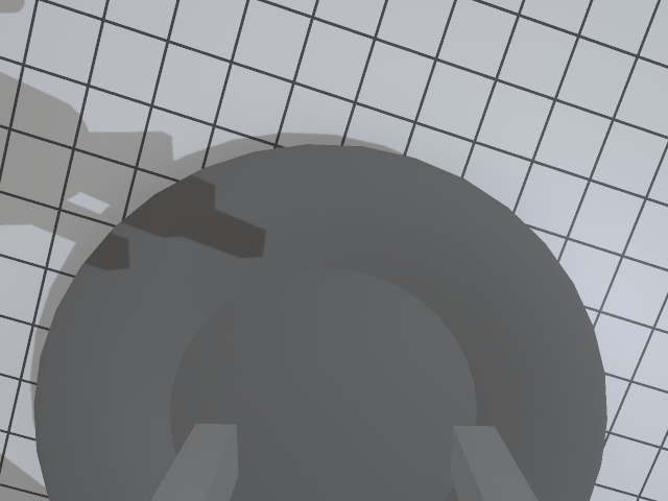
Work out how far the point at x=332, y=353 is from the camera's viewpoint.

approximately 20.2 cm

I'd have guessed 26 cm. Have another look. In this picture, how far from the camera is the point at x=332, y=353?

approximately 20.2 cm

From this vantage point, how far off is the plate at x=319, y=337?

approximately 20.1 cm

